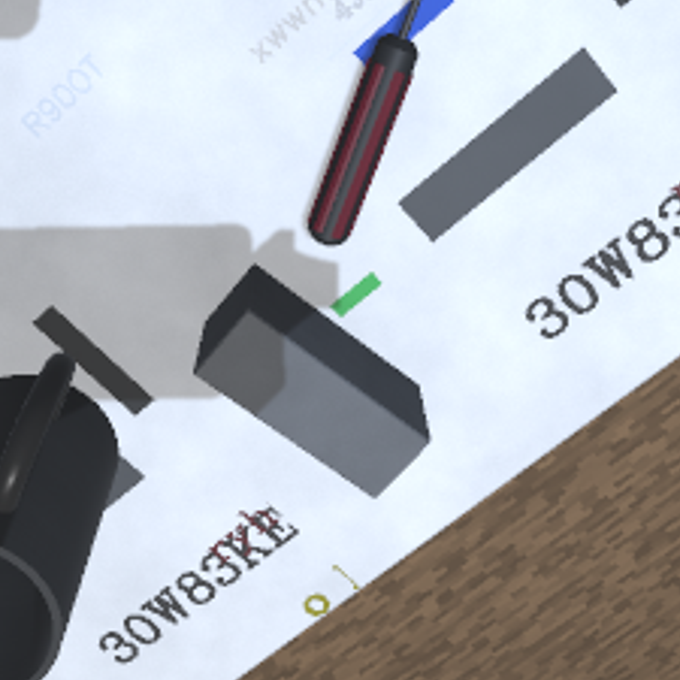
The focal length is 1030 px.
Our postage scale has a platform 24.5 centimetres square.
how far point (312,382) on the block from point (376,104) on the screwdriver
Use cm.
Straight line: 10 centimetres.
